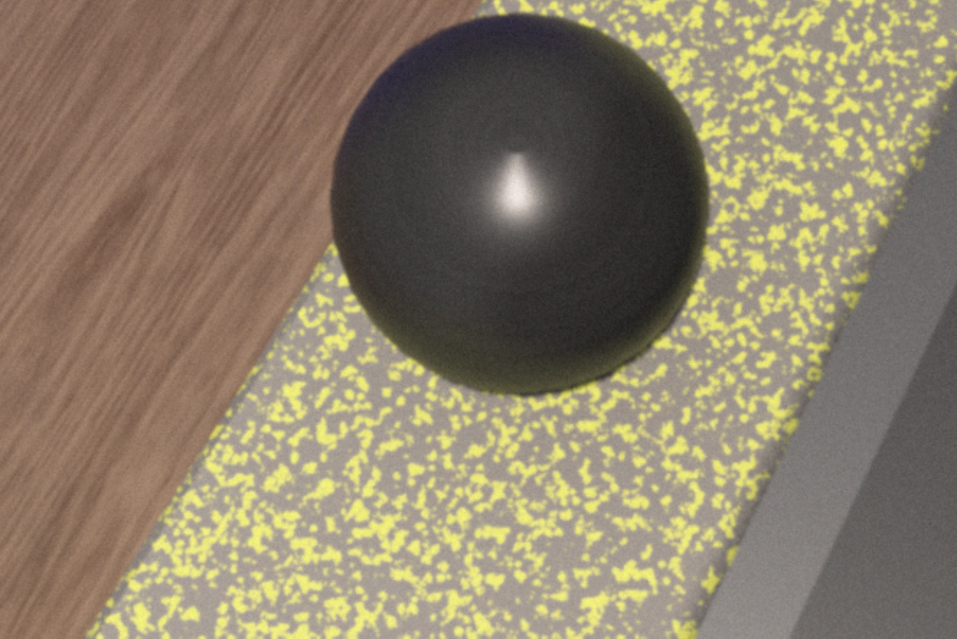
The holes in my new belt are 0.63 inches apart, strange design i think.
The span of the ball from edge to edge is 2 inches.
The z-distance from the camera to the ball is 16 inches.
